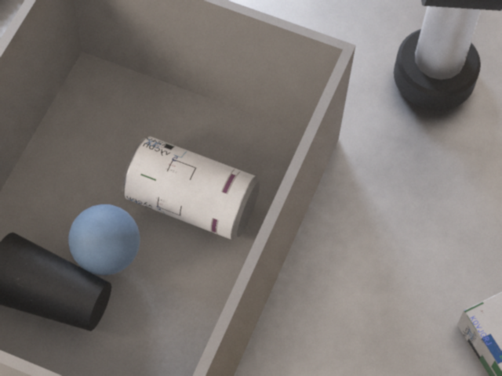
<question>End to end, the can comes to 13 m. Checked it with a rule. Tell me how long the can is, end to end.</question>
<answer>I think there's been a mix-up: it looks like 13 cm, not 13 m.</answer>
